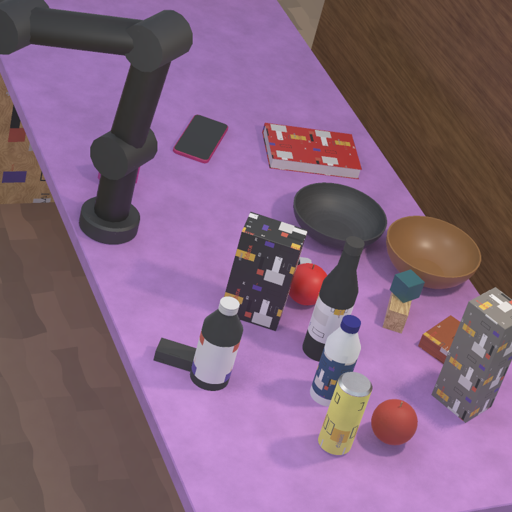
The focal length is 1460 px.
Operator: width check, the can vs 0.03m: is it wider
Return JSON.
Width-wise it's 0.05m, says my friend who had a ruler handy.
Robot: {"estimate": true}
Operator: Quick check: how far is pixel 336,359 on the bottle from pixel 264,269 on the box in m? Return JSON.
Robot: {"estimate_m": 0.2}
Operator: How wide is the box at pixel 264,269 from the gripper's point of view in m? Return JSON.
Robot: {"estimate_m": 0.1}
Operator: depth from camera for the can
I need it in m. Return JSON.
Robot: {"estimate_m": 2.1}
